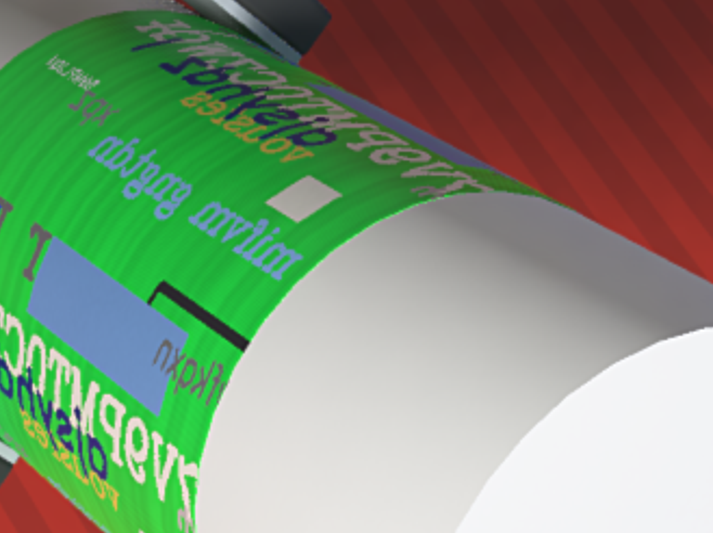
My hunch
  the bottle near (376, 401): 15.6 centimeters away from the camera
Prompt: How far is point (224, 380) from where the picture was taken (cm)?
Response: 26.6 centimeters.

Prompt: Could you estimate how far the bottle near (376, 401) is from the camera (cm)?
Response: 24.8 centimeters.

